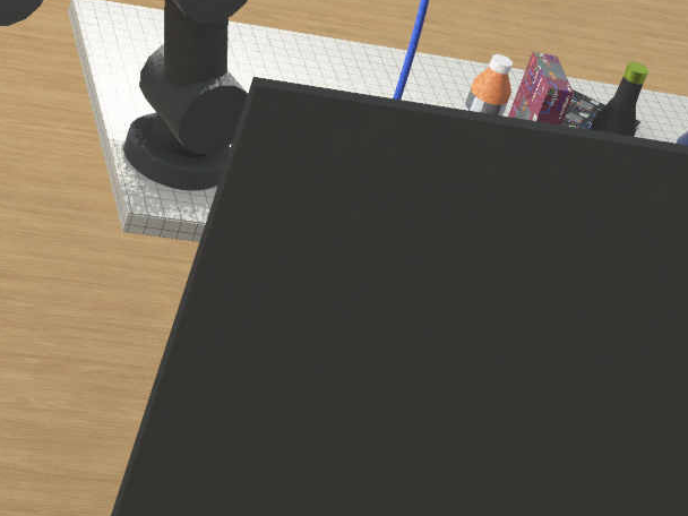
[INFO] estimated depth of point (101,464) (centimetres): 462
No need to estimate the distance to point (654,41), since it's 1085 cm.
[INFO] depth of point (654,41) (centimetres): 1085
